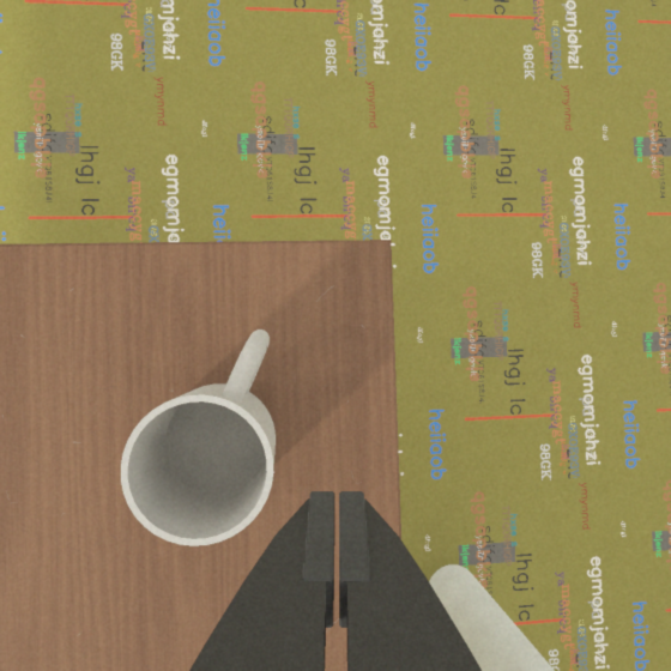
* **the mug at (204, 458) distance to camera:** 31.8 centimetres.
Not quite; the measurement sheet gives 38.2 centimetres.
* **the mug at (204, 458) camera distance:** 38.2 centimetres.
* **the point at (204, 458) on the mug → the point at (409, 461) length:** 81.7 centimetres.
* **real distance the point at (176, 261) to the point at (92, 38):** 97.9 centimetres.
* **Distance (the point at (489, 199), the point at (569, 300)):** 28.6 centimetres.
